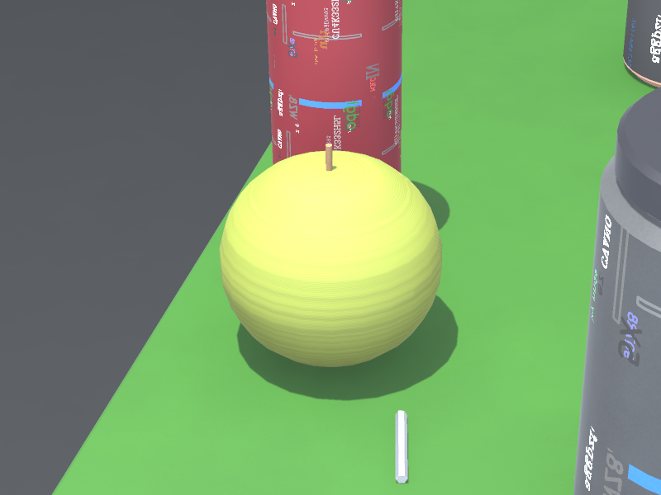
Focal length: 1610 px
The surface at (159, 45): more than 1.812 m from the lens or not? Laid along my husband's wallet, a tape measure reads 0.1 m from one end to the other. Yes
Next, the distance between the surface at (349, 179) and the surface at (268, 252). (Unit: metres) Approx. 0.04 m
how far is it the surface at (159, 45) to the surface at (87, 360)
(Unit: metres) Approx. 0.725 m
